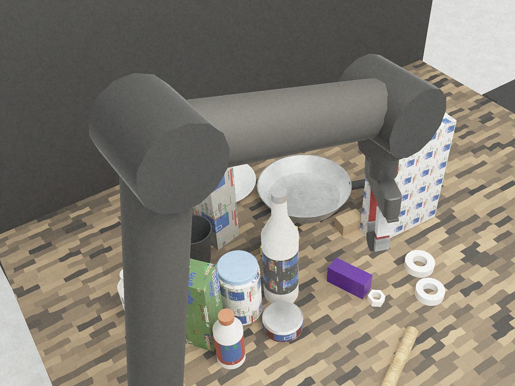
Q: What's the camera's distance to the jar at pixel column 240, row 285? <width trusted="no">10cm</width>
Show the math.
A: Physical span ≈ 8.1 cm
Edges: (220, 290), (260, 285)
Apparent span = √((260 − 220)² + (290 − 285)²) = 40 px
Focal length ≈ 590 px
Distance = focal length × physical span / apparent span = 590 × 8.1 / 40 = 119.5 cm
